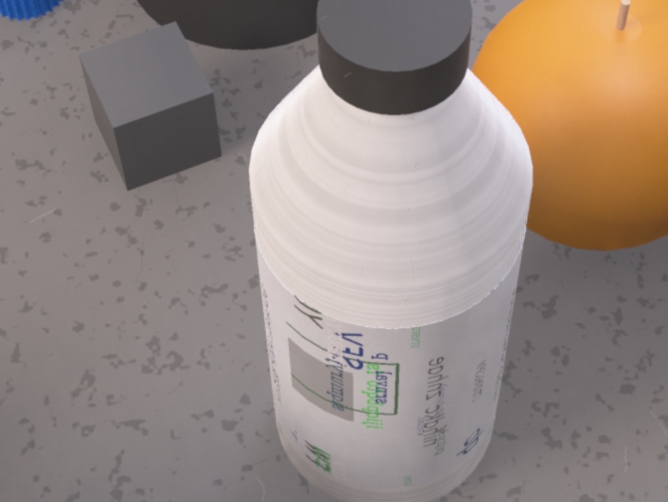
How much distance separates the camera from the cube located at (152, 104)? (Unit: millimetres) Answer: About 431 mm from the camera.
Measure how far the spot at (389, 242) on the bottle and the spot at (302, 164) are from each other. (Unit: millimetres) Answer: Estimated: 24 mm.
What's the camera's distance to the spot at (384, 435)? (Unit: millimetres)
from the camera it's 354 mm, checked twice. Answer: That's 354 mm.
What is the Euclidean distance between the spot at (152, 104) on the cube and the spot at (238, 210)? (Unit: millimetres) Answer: 44 mm
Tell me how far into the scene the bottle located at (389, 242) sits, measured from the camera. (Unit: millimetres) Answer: Depth: 292 mm.
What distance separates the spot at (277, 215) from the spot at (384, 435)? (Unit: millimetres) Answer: Straight line: 78 mm.
